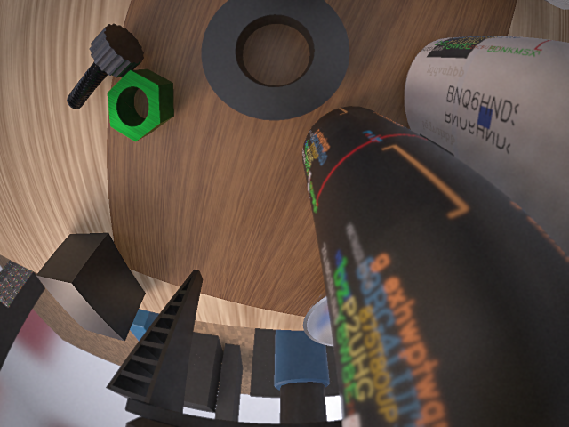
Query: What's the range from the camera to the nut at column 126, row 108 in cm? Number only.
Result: 9.7
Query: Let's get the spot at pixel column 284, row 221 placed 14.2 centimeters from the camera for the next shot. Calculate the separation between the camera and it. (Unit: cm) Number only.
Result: 14.7
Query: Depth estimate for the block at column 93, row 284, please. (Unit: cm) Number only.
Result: 12.9
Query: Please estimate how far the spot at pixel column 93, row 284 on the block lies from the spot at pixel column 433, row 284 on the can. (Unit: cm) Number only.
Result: 19.7
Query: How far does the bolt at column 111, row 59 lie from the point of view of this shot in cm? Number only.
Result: 6.7
